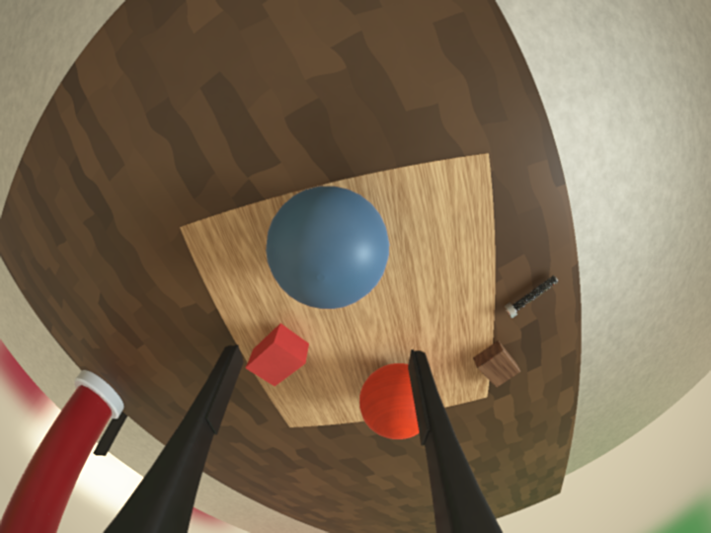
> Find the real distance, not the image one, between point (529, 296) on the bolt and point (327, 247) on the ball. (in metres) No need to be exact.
0.18
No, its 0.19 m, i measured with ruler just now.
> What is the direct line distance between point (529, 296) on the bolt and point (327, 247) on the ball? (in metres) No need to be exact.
0.19
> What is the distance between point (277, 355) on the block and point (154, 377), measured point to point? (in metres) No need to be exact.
0.21
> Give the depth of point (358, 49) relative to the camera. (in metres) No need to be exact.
0.16
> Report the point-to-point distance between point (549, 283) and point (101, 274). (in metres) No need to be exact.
0.43
